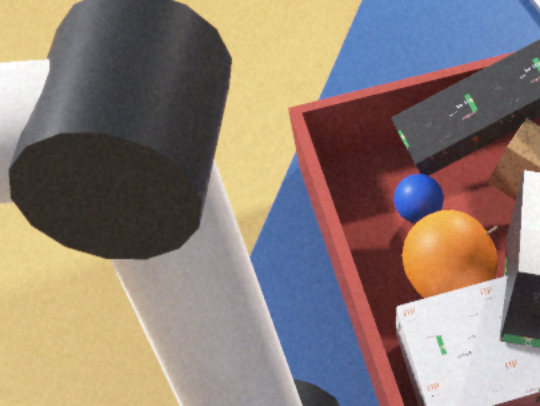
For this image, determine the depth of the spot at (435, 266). 107.4 cm
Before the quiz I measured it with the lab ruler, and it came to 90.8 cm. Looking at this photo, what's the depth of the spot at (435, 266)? 90.8 cm
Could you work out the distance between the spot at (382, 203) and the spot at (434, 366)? 20.7 cm
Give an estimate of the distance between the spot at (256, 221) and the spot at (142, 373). 26.3 cm
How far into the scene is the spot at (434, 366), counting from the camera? 87.5 cm
